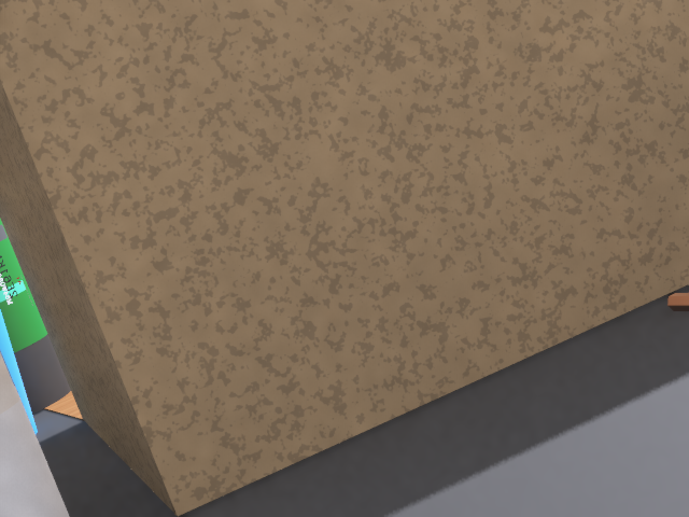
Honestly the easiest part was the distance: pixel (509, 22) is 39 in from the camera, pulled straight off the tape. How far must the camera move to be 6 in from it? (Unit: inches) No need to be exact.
That would be 33 in.

